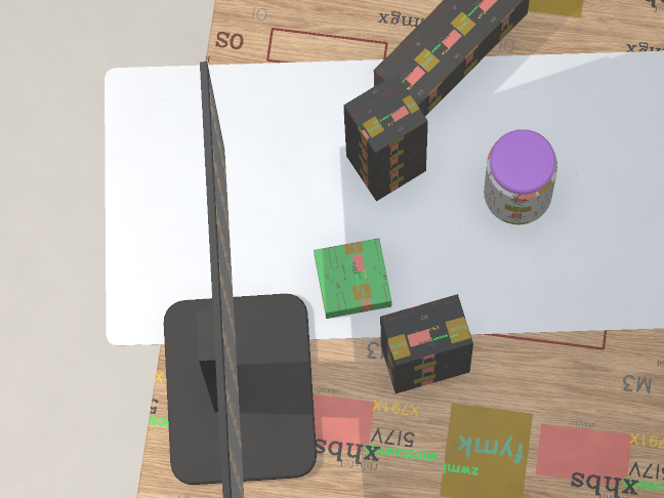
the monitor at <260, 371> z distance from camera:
3.24 metres
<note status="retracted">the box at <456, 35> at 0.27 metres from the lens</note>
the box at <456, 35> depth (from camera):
3.28 metres
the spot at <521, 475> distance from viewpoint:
3.21 metres
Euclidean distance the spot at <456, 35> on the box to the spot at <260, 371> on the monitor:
0.46 metres
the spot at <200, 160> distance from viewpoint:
3.32 metres
